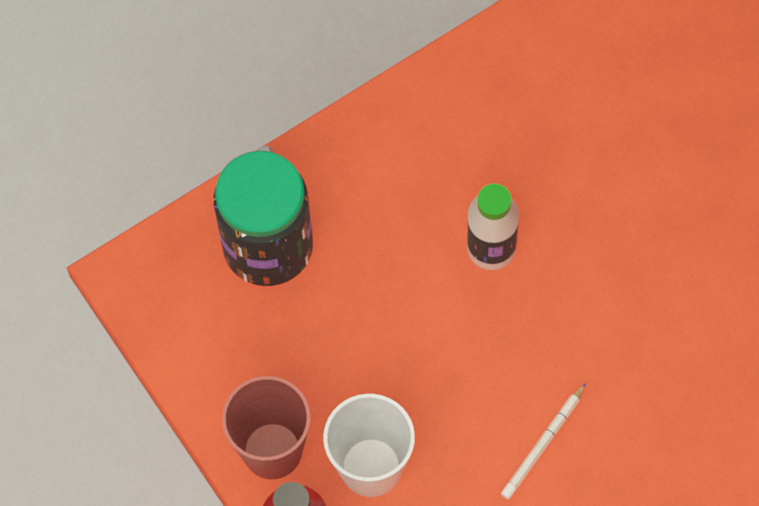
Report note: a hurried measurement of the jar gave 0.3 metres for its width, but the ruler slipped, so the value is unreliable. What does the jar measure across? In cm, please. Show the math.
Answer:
Depth ≈ 239.0 cm
Opposite edges: (218, 227), (309, 209)
Apparent span = √((309 − 218)² + (227 − 209)²) = 93 px
Focal length ≈ 2690 px
Real span = depth × apparent span / focal length = 239.0 × 93 / 2690 = 8.3 cm
